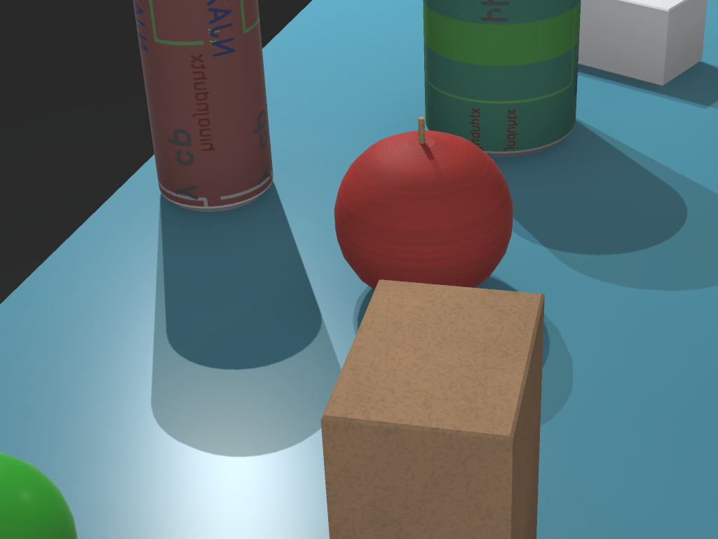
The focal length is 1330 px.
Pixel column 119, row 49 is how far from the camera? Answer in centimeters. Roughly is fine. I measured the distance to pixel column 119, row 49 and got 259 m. Roughly 259 cm. The 259 m figure must have the wrong number or unit.
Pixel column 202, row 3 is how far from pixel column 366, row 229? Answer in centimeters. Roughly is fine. 13 cm
